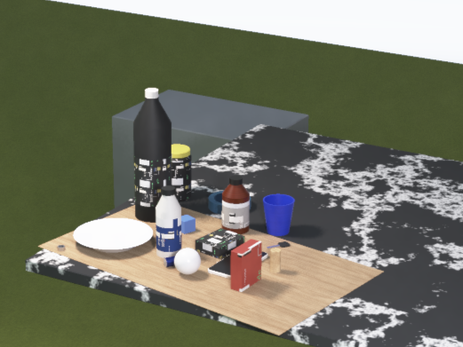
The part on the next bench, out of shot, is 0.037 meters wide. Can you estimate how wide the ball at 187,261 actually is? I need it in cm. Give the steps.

Distance ~ 278.5 cm
Opposite edges: (174, 261), (200, 261)
Apparent size = 200 - 174 = 26 px
Focal length ~ 1310 px
Actual size = distance * apparent size / focal length = 278.5 * 26 / 1310 = 5.5 cm
